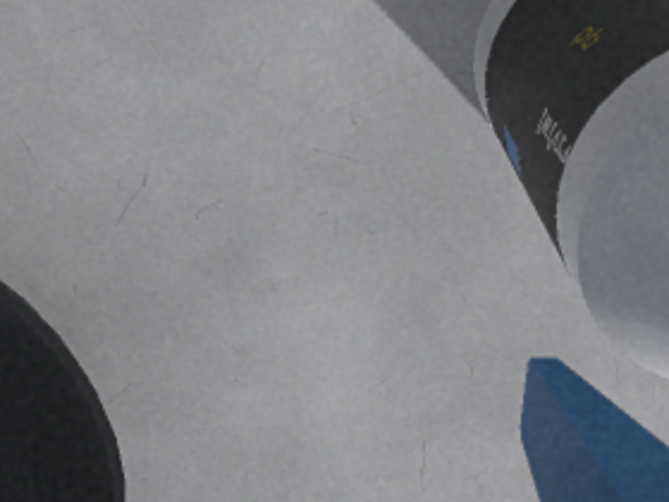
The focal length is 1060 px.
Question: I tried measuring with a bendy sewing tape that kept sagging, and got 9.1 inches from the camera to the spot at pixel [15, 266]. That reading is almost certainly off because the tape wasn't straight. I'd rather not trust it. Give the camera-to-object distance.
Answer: 10.9 inches

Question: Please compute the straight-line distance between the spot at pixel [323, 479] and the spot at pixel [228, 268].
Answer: 3 inches

